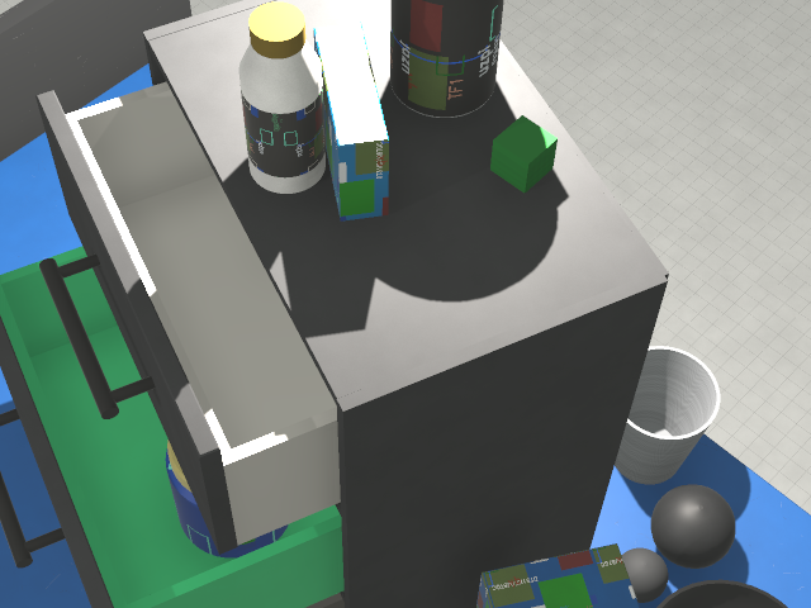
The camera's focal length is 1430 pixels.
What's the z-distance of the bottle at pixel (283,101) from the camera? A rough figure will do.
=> 78 cm.
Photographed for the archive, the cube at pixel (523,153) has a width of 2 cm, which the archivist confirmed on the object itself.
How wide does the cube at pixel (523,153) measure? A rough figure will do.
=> 2 cm.
